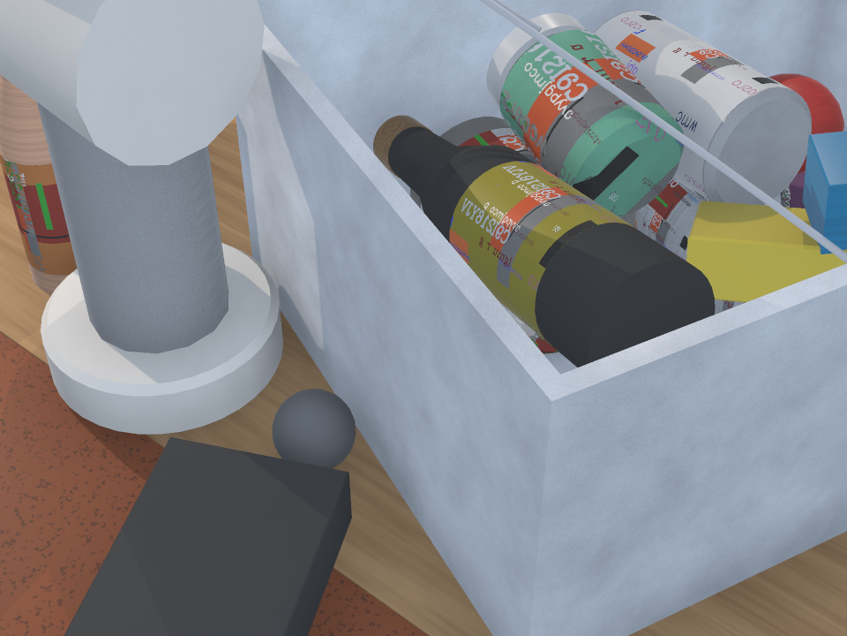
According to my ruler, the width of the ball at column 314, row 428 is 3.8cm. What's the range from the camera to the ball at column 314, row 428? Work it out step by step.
Actual size = 3.8 cm (as stated)
Edge pixels: (274, 418), (355, 434)
Size in the image = √((355 - 274)² + (434 - 418)²) = 83 px
Focal length ≈ 1290 px
Distance = focal length × actual size / size in the image = 1290 × 3.8 / 83 = 59.1 cm
